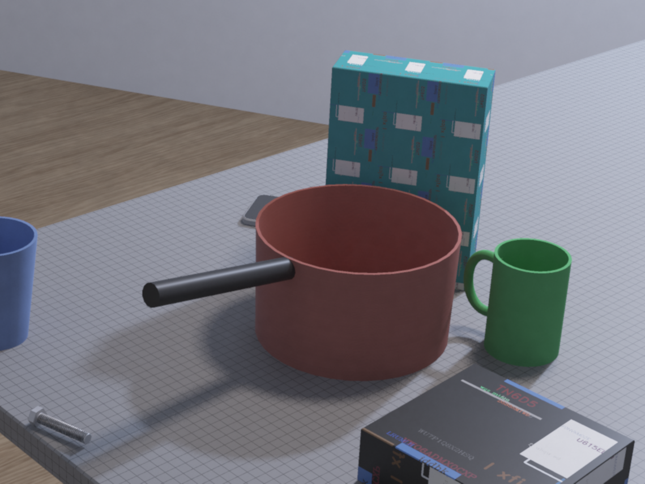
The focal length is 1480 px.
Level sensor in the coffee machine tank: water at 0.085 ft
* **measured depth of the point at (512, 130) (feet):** 7
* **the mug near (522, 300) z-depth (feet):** 5
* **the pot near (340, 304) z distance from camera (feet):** 4
